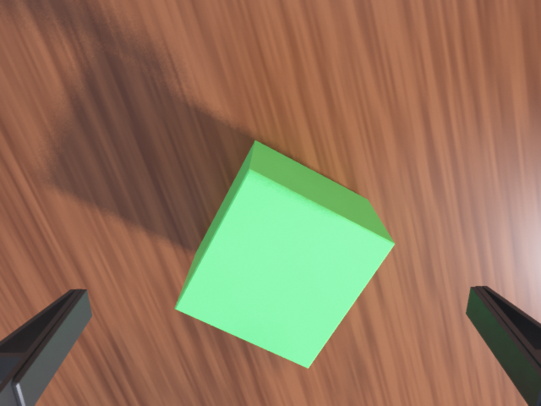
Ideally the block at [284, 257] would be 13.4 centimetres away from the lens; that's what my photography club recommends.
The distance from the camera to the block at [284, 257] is 14.5 centimetres.
